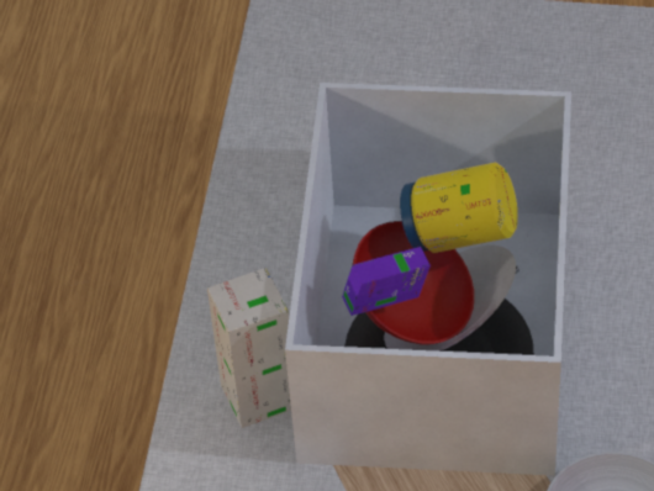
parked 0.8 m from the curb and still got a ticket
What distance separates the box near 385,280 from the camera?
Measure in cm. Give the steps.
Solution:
Physical span ≈ 10.0 cm
Edges: (343, 292), (427, 269)
Span in pixels = √((427 − 343)² + (292 − 269)²) = 87 px
Focal length ≈ 2320 px
Depth = focal length × physical span ÷ span in pixels = 2320 × 10.0 ÷ 87 = 266.7 cm
